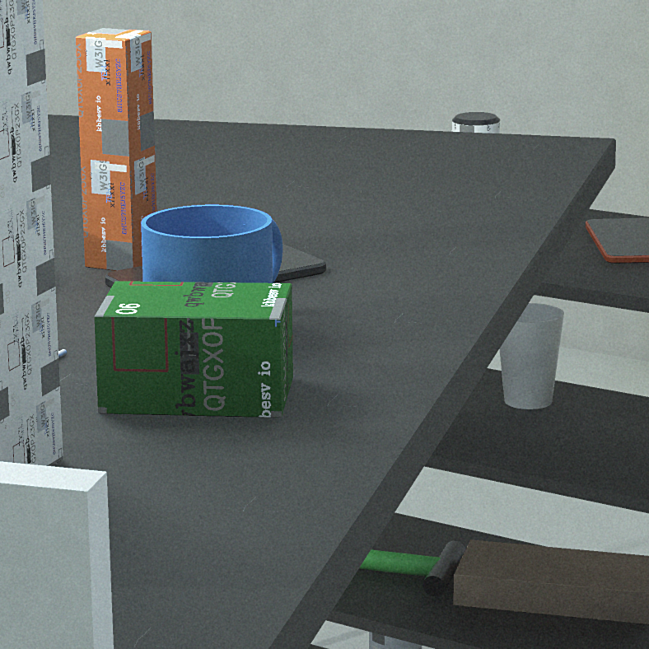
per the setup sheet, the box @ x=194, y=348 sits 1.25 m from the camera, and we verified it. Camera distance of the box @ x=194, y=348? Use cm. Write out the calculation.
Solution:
Distance = 125.0 cm (from the question)
There's nothing to calculate: the depth is 125.0 cm.
